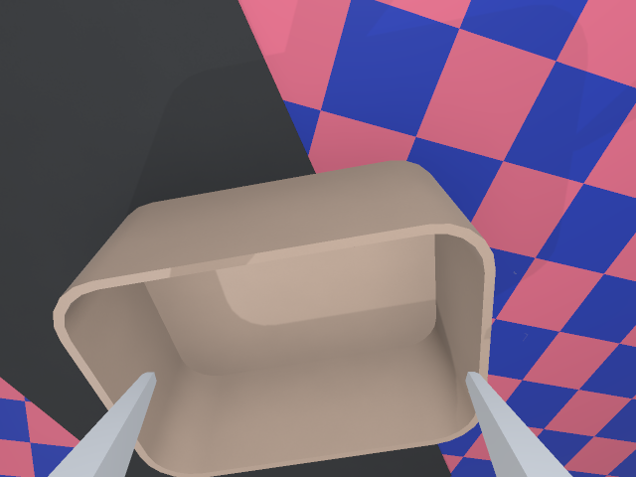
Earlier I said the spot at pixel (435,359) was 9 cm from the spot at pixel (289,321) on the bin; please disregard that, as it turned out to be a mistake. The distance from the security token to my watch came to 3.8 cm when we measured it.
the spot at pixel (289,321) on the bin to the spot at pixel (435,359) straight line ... 8 cm
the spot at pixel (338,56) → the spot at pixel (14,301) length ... 20 cm
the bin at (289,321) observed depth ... 21 cm
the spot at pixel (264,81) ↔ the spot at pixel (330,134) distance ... 3 cm
